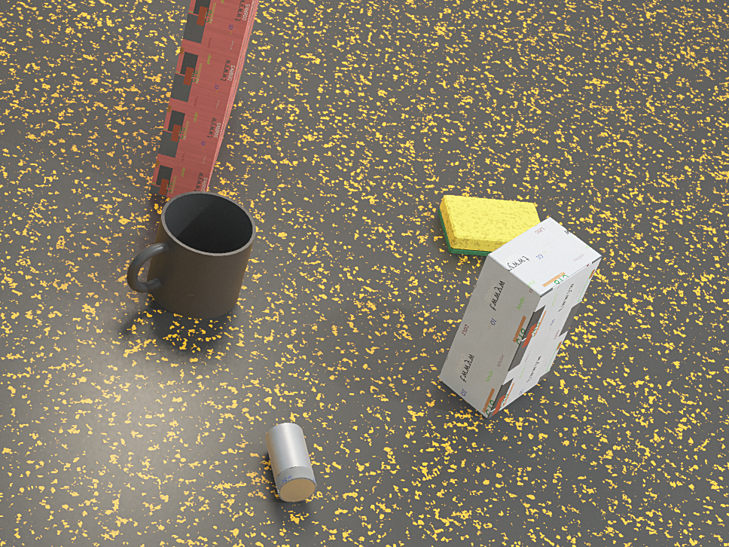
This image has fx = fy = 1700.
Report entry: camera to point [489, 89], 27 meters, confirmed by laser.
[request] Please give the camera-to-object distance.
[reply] I think there's been a mix-up: it looks like 1.97 meters, not 27 meters.
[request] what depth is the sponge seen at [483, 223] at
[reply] 1.74 meters
